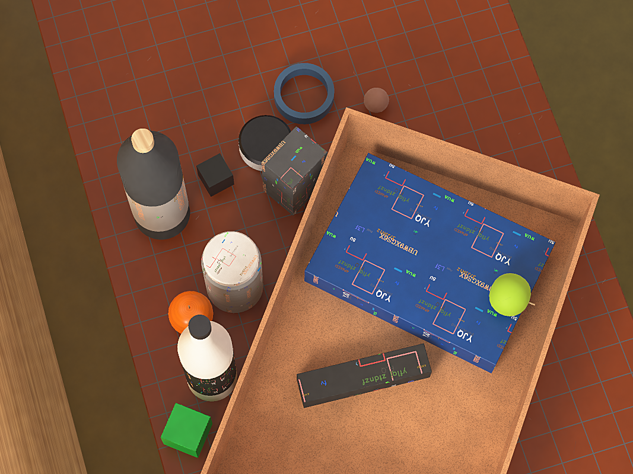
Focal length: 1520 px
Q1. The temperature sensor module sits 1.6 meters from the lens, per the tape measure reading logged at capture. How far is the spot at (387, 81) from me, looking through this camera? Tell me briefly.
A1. It's about 2.44 meters away.

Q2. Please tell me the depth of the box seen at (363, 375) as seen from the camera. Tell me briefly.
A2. Around 2.24 meters.

